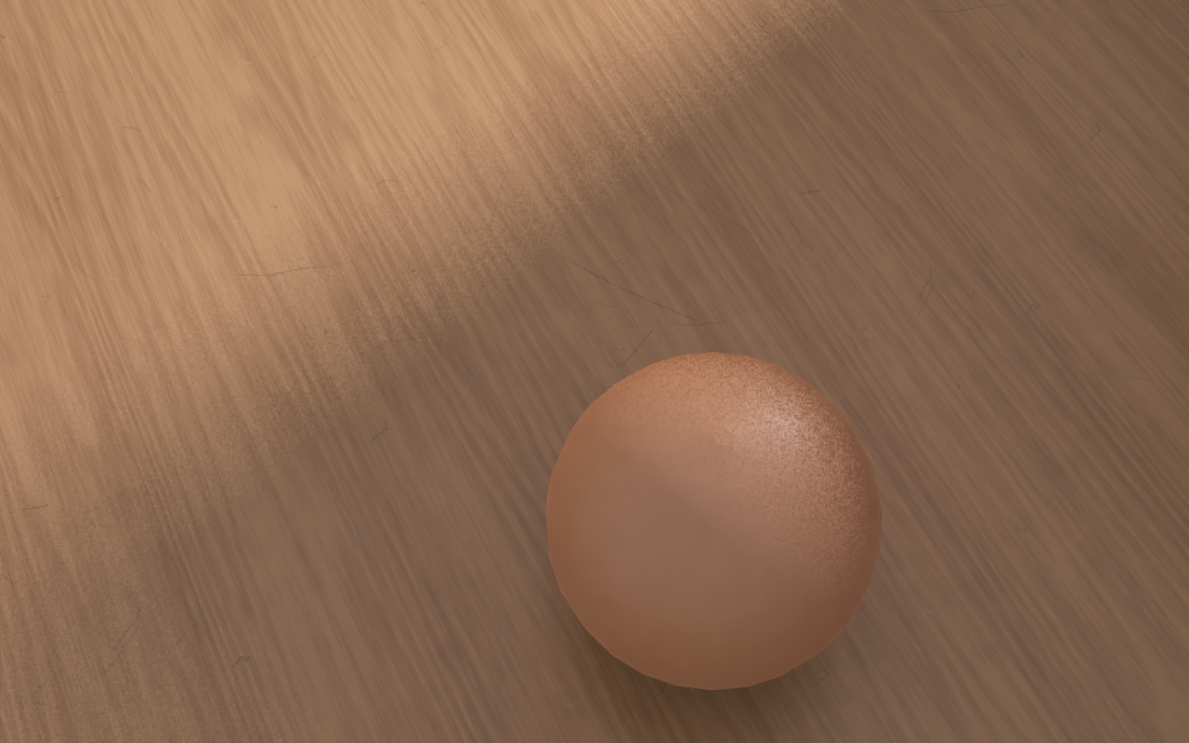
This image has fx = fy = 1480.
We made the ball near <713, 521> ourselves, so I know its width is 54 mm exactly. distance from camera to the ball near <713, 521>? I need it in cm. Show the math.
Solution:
Actual size: about 5.4 cm, as given
Edges: (594, 401), (831, 639)
Size in pixels = sqrt((831 - 594)^2 + (639 - 401)^2) = 336 px
Distance from the camera = focal length * actual size / size in pixels = 1480 * 5.4 / 336 = 23.8 cm
